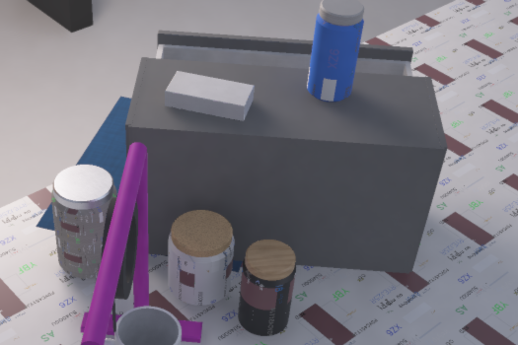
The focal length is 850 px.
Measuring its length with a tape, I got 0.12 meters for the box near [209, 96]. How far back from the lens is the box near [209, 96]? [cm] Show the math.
True size = 12.0 cm, as given
Opposite edges: (166, 87), (251, 103)
Apparent size = sqrt((251 - 166)^2 + (103 - 87)^2) = 86 px
Depth = focal length * true size / apparent size = 850 * 12.0 / 86 = 118.6 cm
